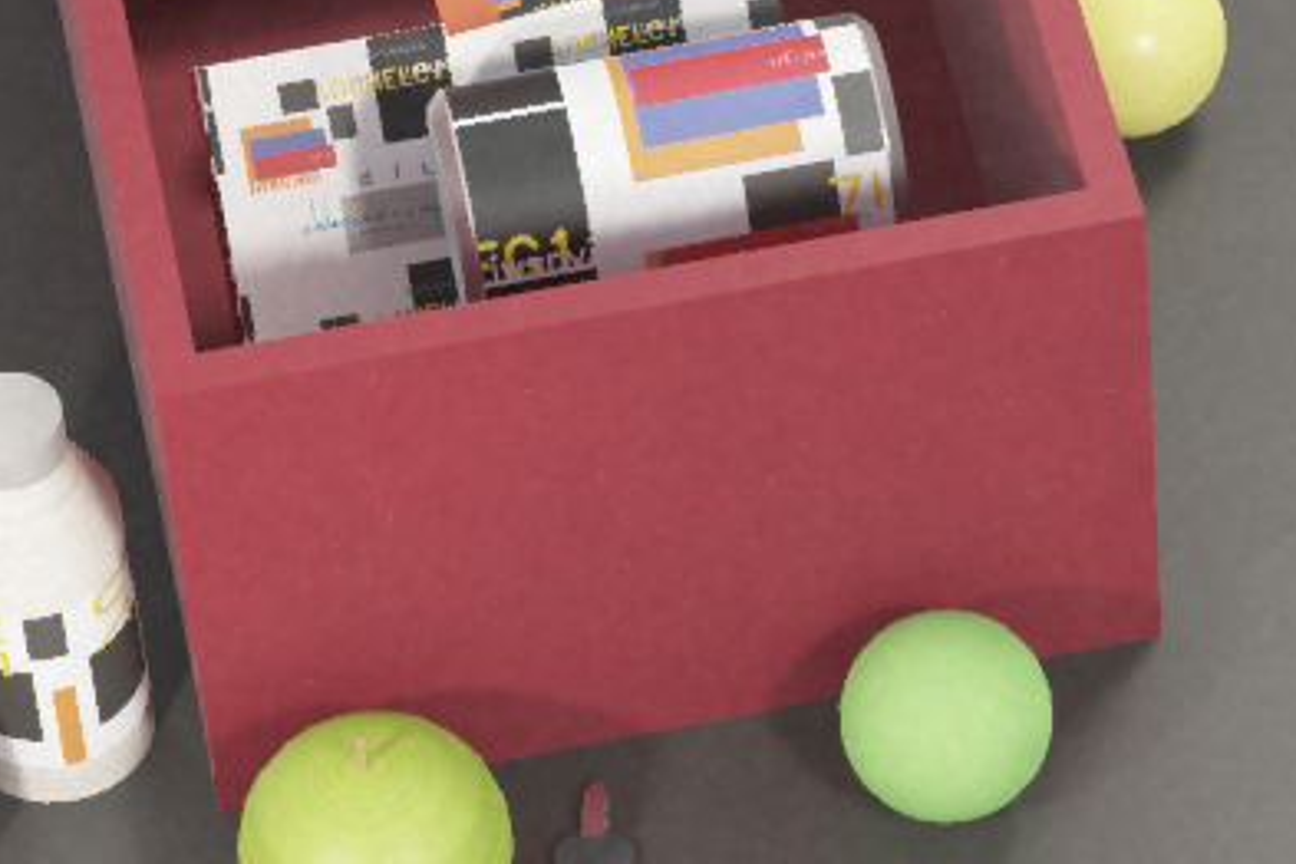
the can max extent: 12 cm
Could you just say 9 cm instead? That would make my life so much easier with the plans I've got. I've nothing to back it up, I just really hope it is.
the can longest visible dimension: 12 cm
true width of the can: 6 cm
